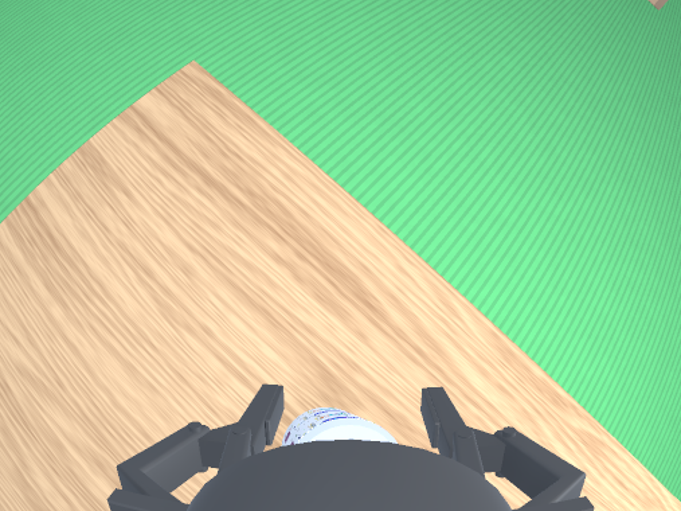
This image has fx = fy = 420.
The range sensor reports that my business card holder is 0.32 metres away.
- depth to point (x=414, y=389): 0.357 metres
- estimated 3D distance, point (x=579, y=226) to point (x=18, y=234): 1.36 metres
